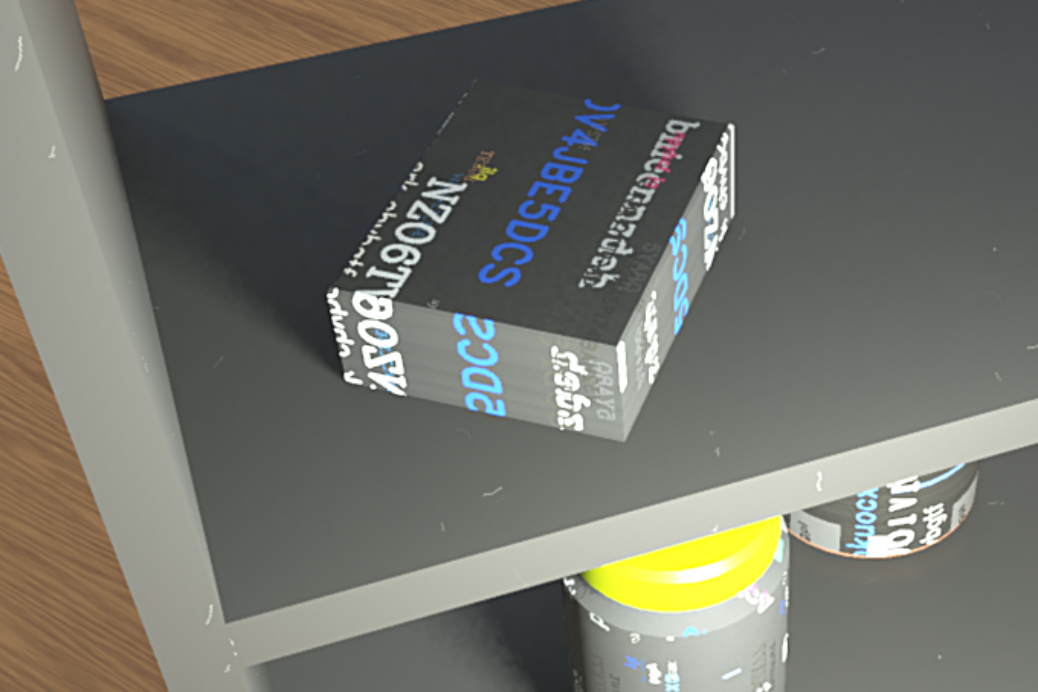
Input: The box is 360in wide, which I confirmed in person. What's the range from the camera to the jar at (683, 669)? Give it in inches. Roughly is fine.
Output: about 18in
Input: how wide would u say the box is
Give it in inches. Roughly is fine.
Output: I think there's been a mix-up: it looks like 3in, not 360in.
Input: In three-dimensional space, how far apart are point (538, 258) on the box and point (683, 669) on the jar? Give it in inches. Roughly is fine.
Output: about 5in
